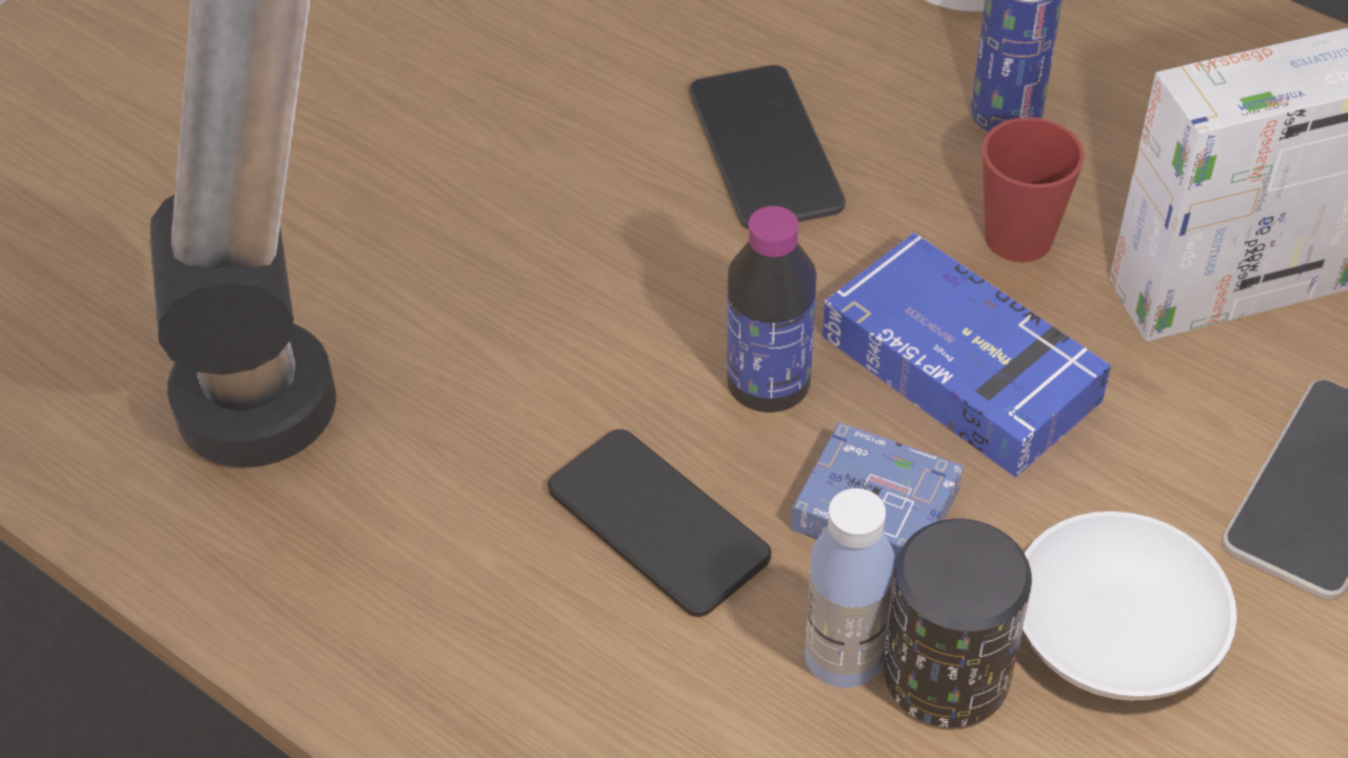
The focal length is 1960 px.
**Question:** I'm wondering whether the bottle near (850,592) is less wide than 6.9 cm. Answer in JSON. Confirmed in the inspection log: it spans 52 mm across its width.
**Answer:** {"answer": true}

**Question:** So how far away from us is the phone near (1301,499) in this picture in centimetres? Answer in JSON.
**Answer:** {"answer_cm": 142}

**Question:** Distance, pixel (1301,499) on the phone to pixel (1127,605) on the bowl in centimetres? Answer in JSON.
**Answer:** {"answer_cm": 16.3}

